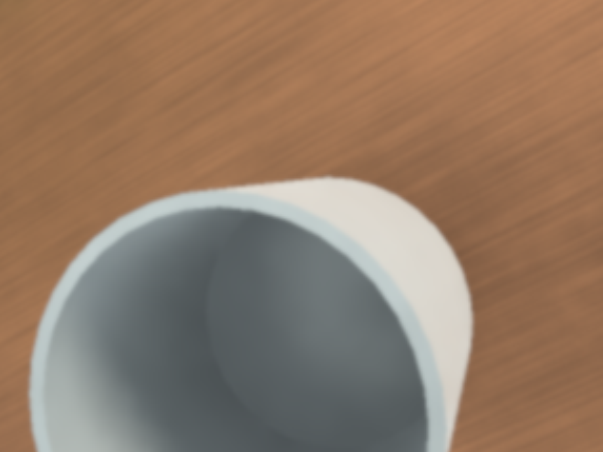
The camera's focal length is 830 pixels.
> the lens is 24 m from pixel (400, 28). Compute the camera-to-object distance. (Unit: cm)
Roughly 23.9 cm. The 24 m figure must have the wrong number or unit.
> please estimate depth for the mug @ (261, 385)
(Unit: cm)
25.3 cm
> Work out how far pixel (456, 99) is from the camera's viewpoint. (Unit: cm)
23.7 cm
